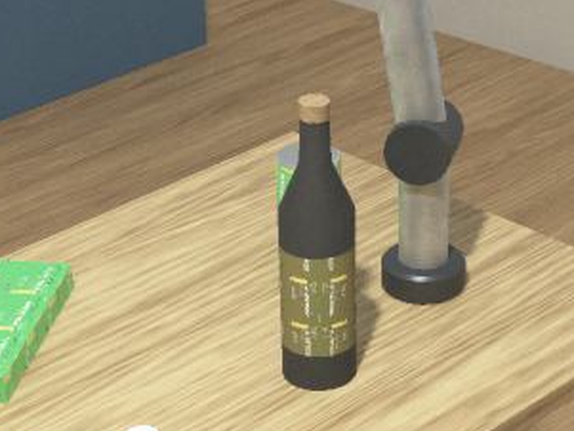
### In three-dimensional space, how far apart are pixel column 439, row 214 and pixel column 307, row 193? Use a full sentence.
A string stretched from pixel column 439, row 214 to pixel column 307, row 193 would measure 0.8 ft.

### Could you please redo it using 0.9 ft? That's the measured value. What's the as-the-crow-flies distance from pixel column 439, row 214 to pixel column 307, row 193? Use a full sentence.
The direct distance between pixel column 439, row 214 and pixel column 307, row 193 works out to 0.9 ft.

